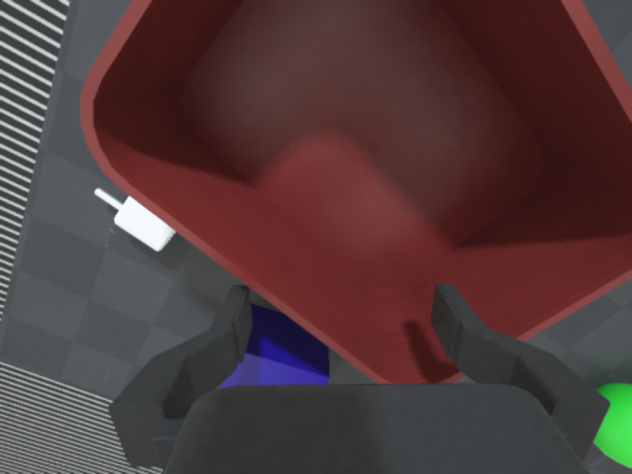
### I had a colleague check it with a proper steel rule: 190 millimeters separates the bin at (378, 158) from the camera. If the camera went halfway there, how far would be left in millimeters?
95 millimeters

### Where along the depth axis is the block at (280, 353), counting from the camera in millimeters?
about 211 millimeters

